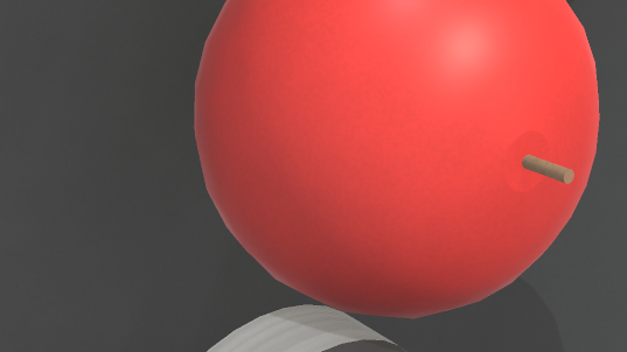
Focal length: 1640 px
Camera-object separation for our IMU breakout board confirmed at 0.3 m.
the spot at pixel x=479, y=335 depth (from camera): 0.35 m.
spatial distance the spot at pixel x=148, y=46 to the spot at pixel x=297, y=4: 0.05 m.
